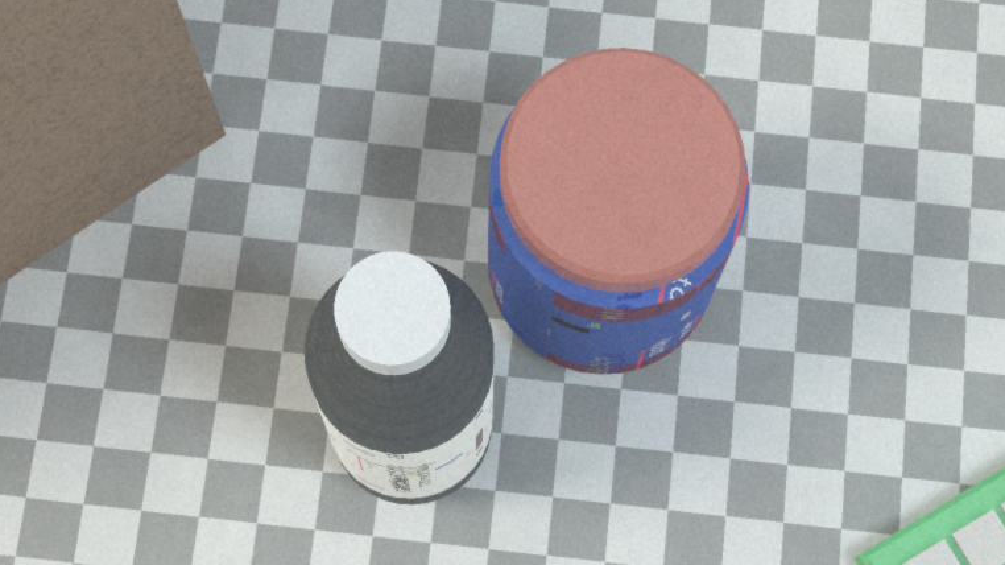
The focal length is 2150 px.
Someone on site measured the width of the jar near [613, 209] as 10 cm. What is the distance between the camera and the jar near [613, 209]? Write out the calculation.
Real size ≈ 10.0 cm (given)
Edge pixels: (488, 211), (745, 211)
Size in the image = 745 − 488 = 257 px
Depth = focal length × real size / size in the image = 2150 × 10.0 / 257 = 83.7 cm
